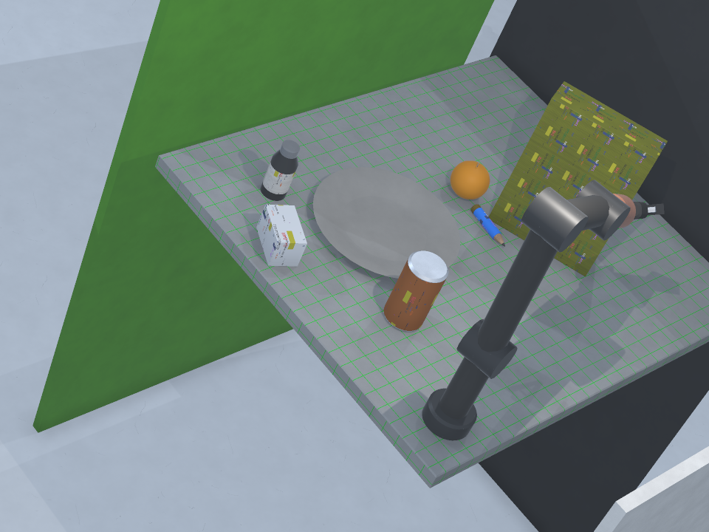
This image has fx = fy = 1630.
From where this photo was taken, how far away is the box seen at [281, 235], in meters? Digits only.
2.5

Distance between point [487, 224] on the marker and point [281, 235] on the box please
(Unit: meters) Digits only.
0.4

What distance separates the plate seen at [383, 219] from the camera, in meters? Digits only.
2.7

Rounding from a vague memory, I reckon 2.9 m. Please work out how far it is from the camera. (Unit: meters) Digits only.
2.7

